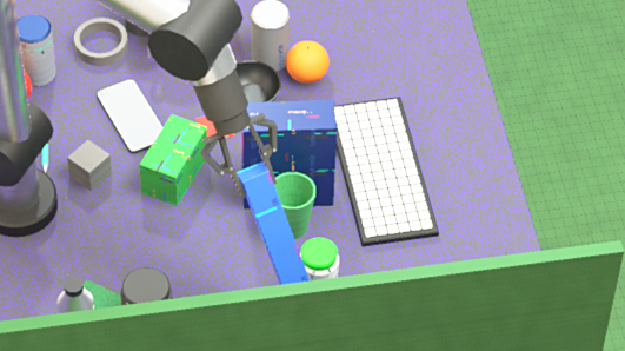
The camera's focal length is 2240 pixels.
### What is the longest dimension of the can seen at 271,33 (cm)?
12cm.

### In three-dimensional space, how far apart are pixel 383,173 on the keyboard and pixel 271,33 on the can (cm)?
32cm.

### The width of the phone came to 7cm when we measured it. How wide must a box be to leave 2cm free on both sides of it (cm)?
11cm.

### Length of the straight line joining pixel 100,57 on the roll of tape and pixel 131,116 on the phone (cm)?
13cm.

